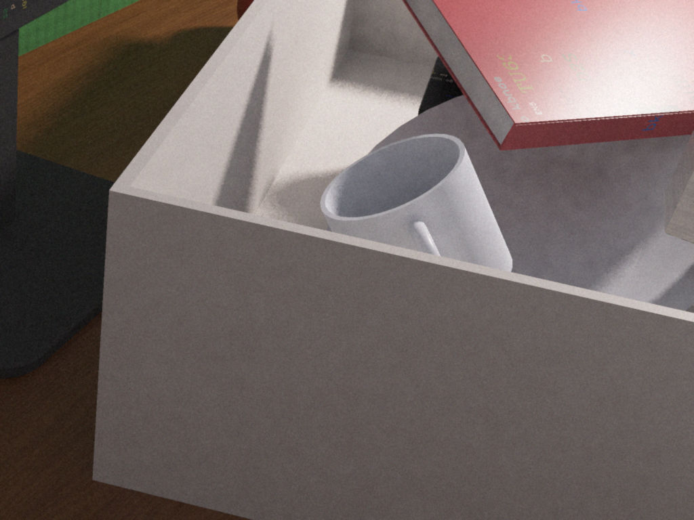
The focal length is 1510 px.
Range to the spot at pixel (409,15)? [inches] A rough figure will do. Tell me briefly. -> About 49in from the camera.
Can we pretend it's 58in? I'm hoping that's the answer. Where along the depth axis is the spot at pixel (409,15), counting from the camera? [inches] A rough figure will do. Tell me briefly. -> About 49in.
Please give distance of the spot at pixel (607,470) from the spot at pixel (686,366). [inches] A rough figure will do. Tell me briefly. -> I get 3in.
